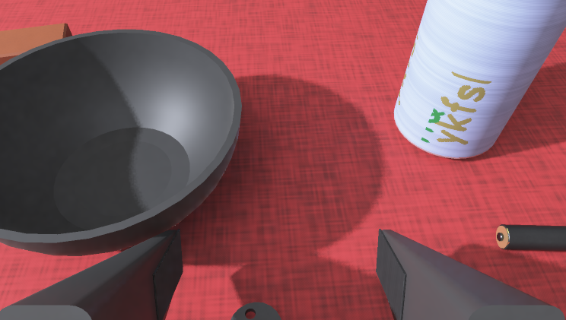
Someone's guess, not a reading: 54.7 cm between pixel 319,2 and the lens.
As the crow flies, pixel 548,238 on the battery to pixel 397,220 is 5.9 cm.
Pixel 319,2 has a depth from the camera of 30.4 cm.
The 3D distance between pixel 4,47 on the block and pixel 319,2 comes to 20.5 cm.
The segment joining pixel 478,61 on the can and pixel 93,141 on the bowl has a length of 17.9 cm.
